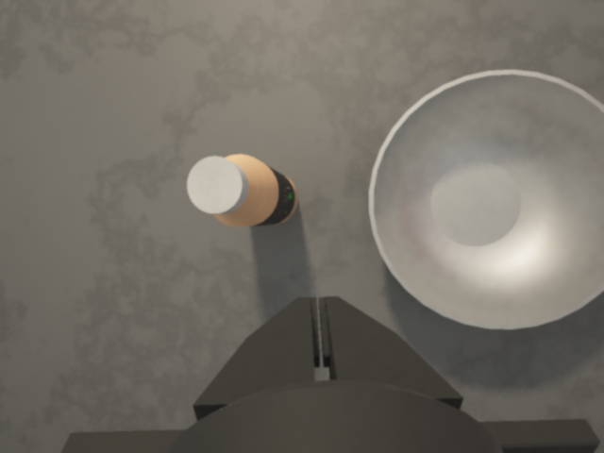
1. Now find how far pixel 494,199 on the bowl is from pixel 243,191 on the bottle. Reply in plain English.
The direct distance between pixel 243,191 on the bottle and pixel 494,199 on the bowl works out to 21.5 cm.
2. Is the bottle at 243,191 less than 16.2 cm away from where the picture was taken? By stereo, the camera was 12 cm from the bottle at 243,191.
yes
